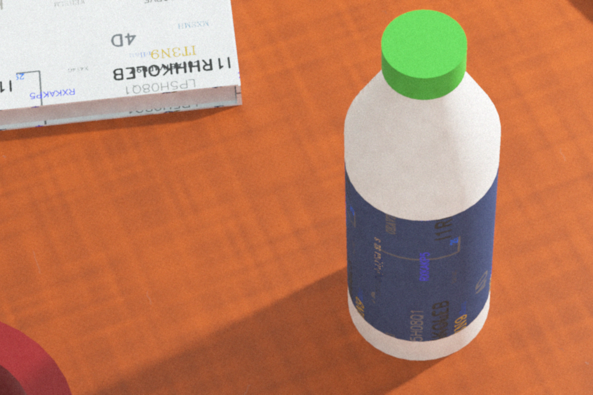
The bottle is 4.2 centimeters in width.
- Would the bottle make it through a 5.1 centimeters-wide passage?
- Yes
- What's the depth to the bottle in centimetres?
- Approximately 67.3 centimeters
